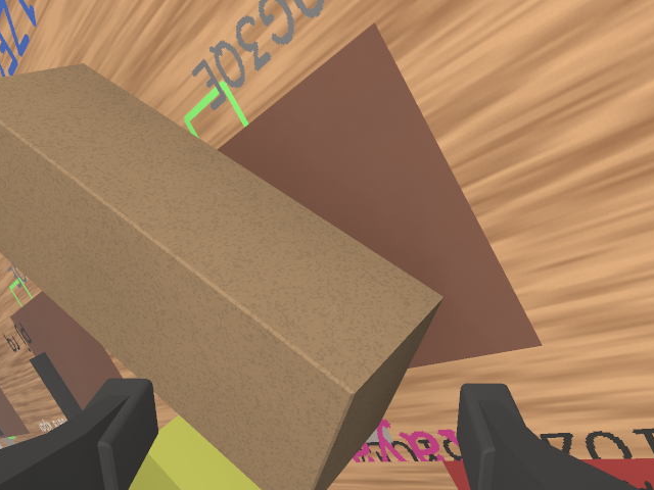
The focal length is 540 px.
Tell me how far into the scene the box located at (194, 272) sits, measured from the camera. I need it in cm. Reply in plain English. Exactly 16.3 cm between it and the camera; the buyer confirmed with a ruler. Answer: Measured from the camera, the box located at (194, 272) is 16.3 cm away.
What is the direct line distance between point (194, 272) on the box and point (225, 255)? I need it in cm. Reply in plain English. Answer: In the real scene, point (194, 272) on the box and point (225, 255) are separated by 1.2 cm, point to point.
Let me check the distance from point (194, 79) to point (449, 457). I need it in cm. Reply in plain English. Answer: The direct distance between point (194, 79) and point (449, 457) works out to 17.9 cm.
